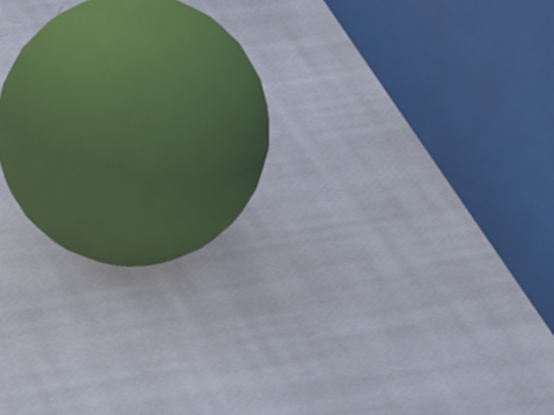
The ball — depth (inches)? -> 21.8
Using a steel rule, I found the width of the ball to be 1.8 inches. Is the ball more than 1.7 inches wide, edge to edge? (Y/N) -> Y
